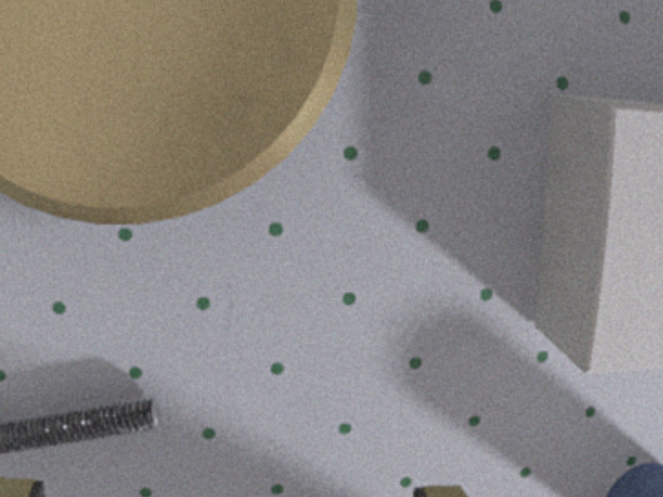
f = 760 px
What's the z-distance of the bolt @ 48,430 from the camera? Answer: Roughly 165 millimeters from the viewpoint.
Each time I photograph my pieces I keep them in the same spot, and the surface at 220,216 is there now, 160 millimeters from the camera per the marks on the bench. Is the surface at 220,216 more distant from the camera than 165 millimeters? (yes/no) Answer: no
